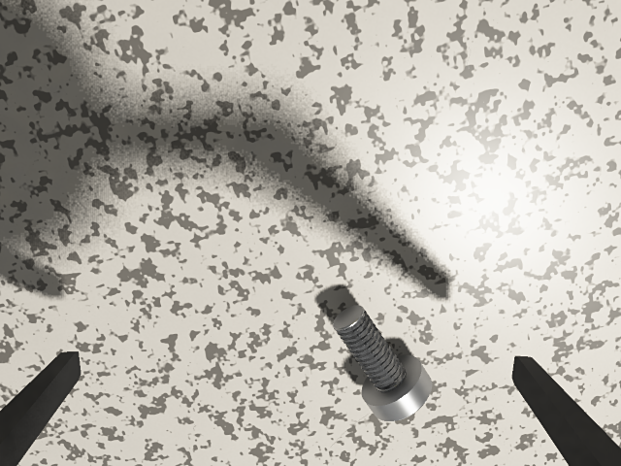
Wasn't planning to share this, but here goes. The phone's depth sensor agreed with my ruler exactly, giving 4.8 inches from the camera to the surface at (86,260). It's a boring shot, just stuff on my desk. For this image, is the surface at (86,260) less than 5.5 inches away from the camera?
yep
